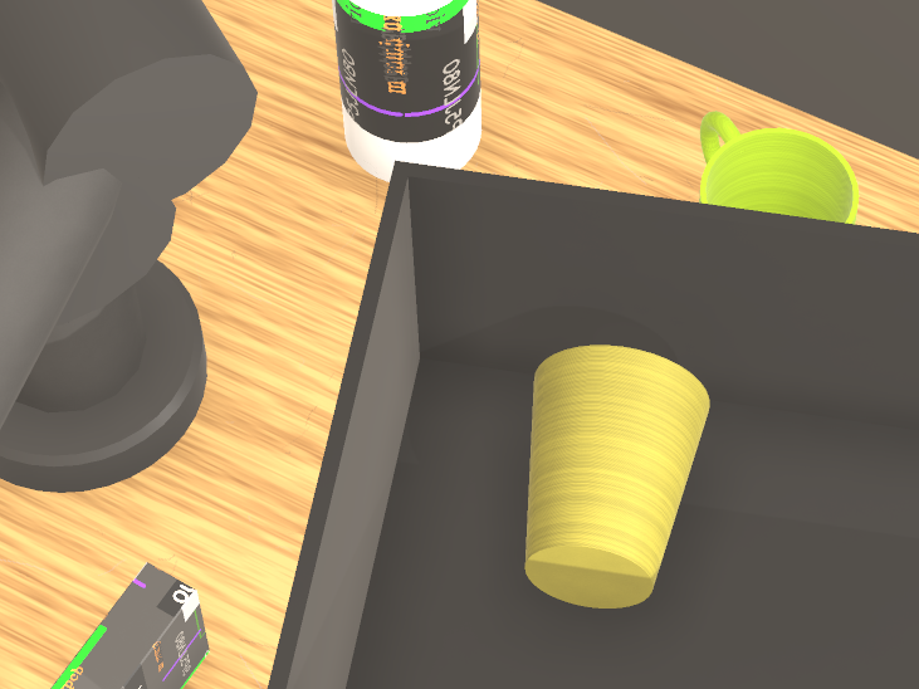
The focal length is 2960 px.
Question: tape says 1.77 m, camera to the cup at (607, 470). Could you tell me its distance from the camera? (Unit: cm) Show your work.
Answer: Distance = 177.0 cm, as given
No estimate is needed, so the answer is 177.0 cm.
